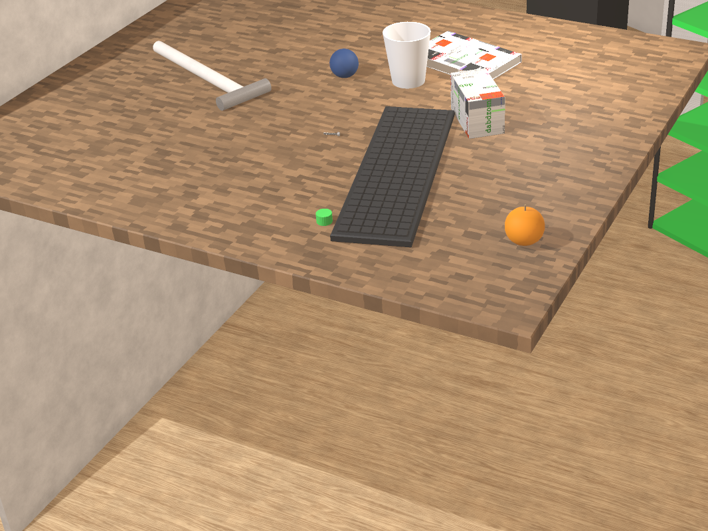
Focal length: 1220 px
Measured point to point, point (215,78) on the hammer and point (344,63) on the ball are 0.8 feet apart.
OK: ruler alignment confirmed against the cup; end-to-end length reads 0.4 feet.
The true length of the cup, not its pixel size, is 0.4 feet.
